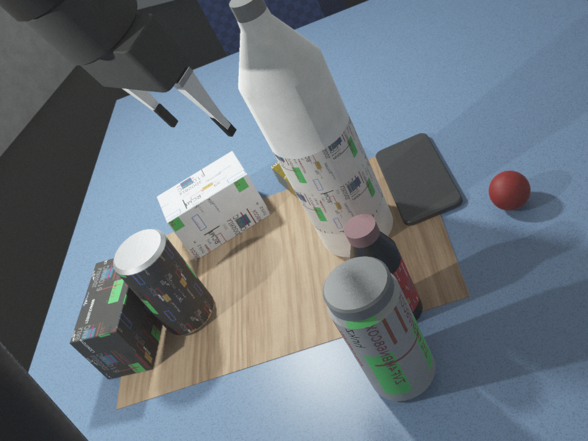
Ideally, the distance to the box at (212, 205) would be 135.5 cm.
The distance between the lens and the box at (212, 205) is 83.9 cm.
